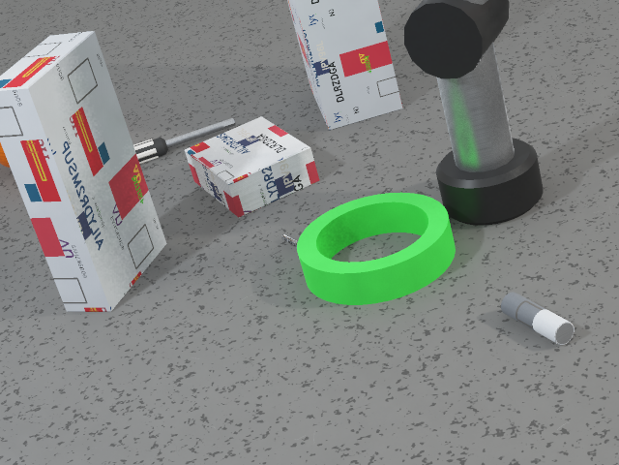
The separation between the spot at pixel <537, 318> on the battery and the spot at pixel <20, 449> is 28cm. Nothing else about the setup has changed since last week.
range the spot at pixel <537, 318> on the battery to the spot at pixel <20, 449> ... 28cm
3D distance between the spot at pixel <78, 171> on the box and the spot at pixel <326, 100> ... 23cm
